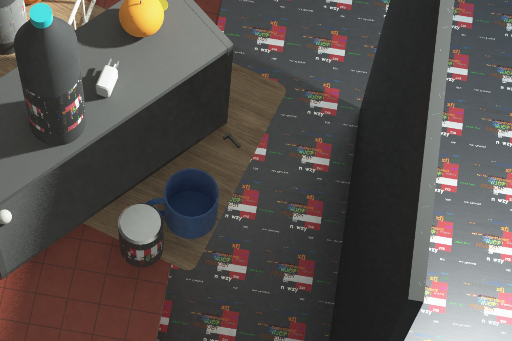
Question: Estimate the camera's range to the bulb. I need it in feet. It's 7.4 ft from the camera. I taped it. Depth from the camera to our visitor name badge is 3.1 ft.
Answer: 7.4 ft

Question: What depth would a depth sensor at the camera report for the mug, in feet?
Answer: About 7.6 ft

